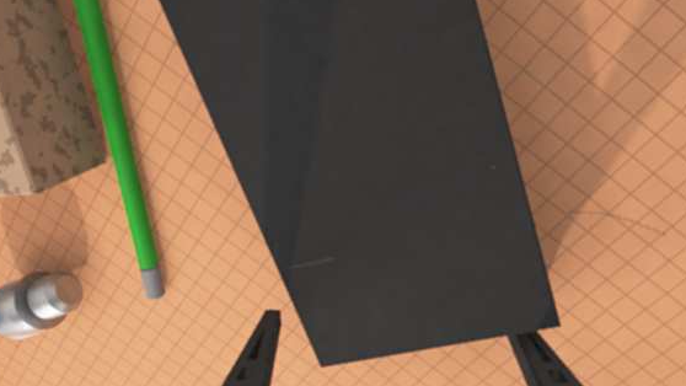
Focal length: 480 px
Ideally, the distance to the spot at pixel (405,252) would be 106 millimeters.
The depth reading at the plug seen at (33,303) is 175 millimeters.
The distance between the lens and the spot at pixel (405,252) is 135 millimeters.
